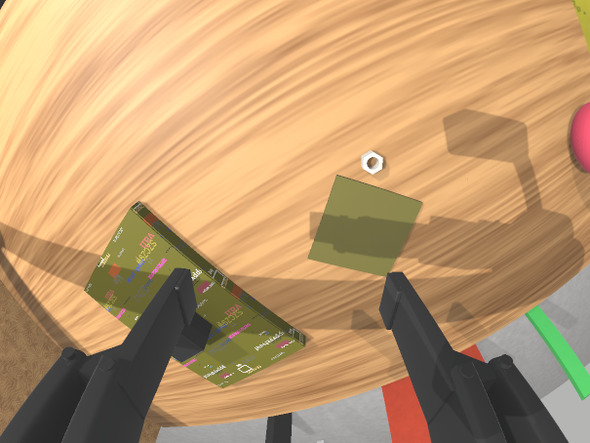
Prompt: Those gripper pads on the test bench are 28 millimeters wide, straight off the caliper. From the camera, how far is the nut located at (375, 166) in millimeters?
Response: 176

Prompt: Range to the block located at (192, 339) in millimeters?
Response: 199

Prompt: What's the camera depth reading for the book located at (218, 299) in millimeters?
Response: 214

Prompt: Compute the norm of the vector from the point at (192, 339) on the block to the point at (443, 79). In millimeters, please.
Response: 265

